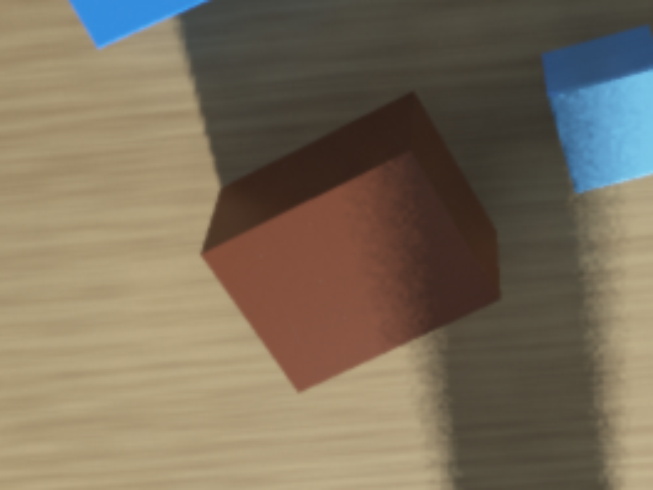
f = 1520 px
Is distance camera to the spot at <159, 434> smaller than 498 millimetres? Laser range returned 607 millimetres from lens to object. nope
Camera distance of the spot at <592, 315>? 567 millimetres
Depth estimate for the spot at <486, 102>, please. 530 millimetres
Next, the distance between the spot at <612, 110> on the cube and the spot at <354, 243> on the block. 95 millimetres
